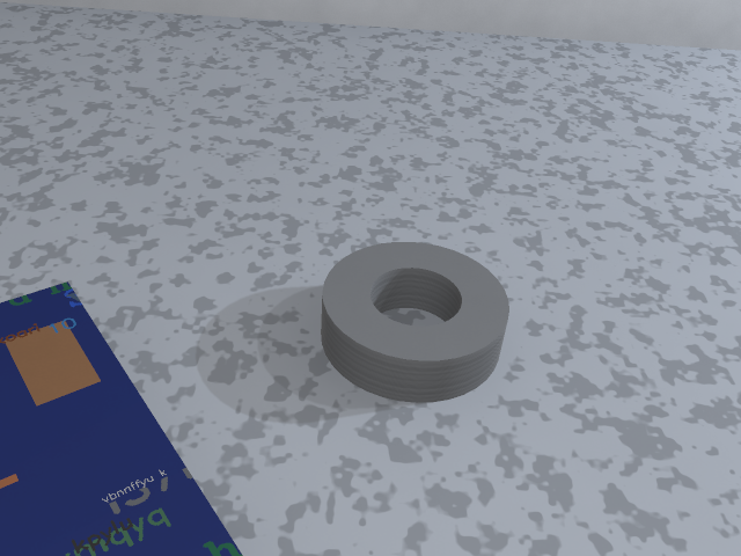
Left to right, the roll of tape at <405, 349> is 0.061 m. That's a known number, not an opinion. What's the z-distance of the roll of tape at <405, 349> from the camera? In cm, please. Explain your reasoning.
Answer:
Real span ≈ 6.1 cm (given)
Endpoints: (322, 307), (502, 337)
Apparent span = √((502 − 322)² + (337 − 307)²) = 182 px
Focal length ≈ 770 px
Distance = focal length × real span / apparent span = 770 × 6.1 / 182 = 25.8 cm
